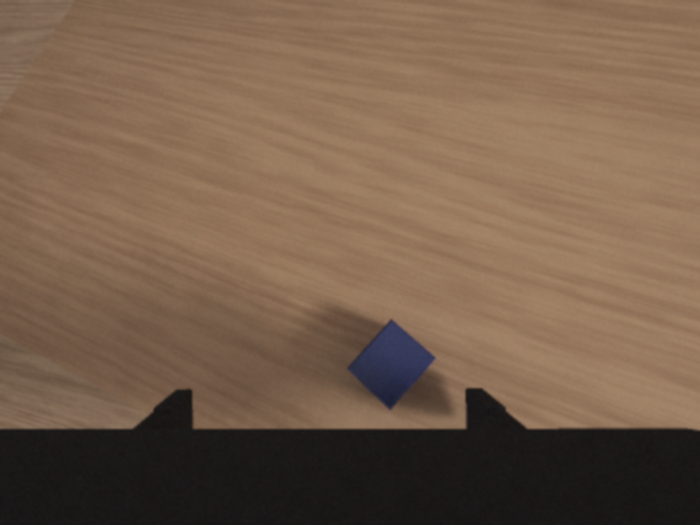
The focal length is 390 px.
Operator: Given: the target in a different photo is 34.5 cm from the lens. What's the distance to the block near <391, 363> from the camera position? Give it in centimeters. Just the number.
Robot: 15.3
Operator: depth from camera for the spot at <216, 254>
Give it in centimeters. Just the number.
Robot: 20.5
